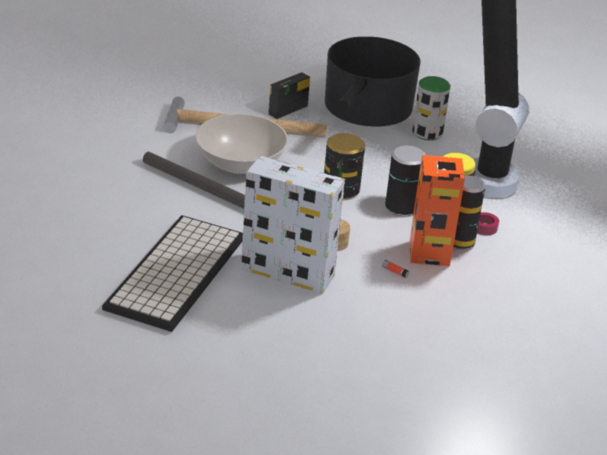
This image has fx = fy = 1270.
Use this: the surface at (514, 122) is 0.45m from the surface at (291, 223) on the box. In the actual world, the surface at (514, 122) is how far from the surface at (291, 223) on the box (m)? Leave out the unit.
0.45

